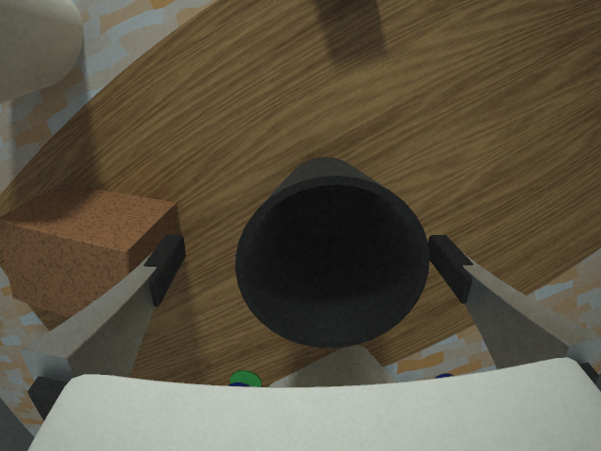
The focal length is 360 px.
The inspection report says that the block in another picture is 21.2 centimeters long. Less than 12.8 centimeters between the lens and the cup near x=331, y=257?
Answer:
no
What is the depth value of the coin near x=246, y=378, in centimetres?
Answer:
26.2 centimeters
